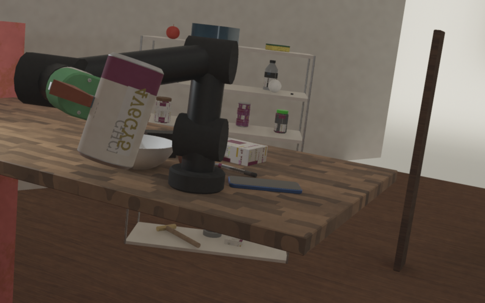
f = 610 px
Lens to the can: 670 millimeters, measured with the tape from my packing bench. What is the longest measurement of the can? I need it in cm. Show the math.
Distance from the camera ~ 67.0 cm (from the question)
Opposite edges: (102, 164), (137, 60)
Size in the image = sqrt((137 - 102)**2 + (164 - 60)**2) = 110 px
Actual size = distance from the camera * size in the image / focal length = 67.0 * 110 / 610 = 12.1 cm
